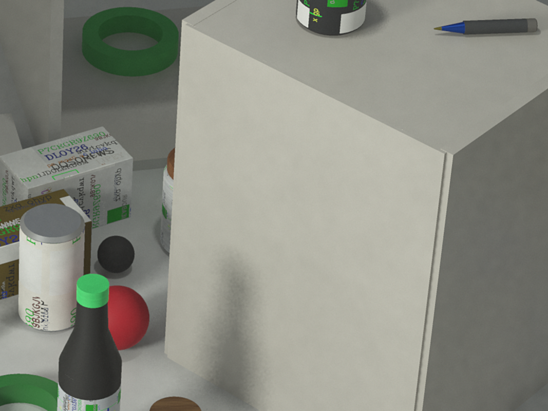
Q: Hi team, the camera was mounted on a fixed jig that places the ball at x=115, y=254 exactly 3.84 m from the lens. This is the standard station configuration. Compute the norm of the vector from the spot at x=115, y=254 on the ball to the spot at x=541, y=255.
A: About 0.6 m
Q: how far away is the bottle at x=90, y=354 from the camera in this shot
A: About 3.41 m
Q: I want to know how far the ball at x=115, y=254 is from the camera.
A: 3.84 m
